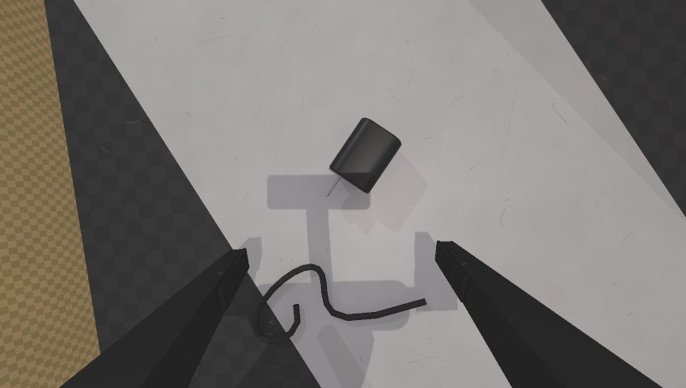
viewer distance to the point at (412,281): 186 mm
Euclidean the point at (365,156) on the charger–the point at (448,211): 74 mm
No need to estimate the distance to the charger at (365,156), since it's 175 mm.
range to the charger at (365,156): 175 mm
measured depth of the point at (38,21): 500 mm
